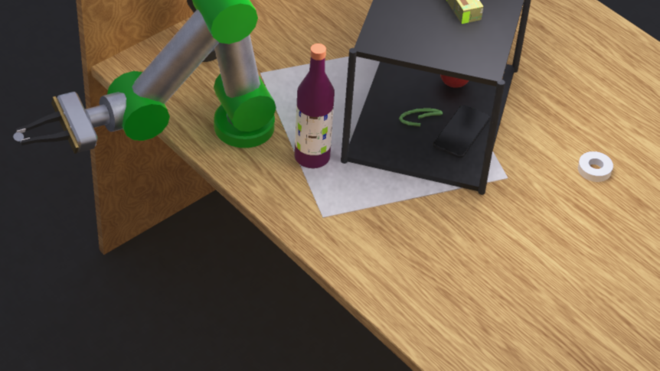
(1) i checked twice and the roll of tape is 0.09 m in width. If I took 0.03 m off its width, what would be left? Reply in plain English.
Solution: That comes to 0.06 m.
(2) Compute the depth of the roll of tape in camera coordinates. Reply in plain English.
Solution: It's 4.09 m away.
